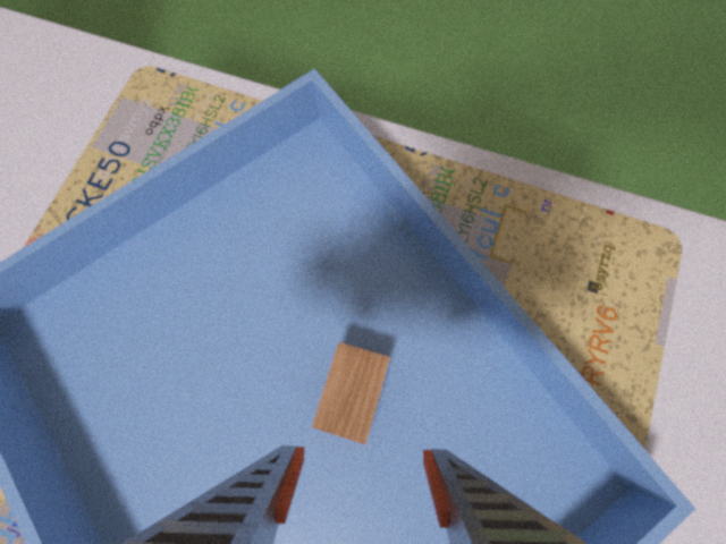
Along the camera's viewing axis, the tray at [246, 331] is 212mm out.
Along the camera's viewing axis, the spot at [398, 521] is 187mm out.
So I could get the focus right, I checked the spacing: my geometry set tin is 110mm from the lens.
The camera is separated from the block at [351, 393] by 187mm.
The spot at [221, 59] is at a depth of 1092mm.
